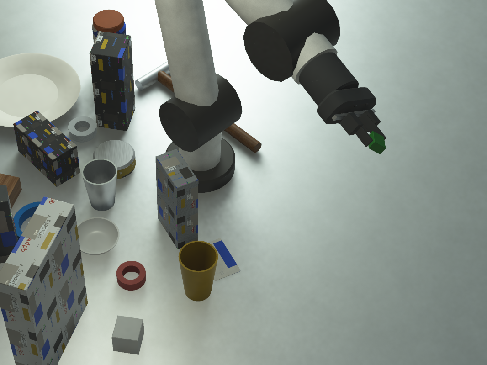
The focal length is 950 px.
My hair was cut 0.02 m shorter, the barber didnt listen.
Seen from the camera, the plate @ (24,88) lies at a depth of 2.09 m.
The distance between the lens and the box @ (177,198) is 1.69 m.
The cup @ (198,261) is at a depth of 1.72 m.
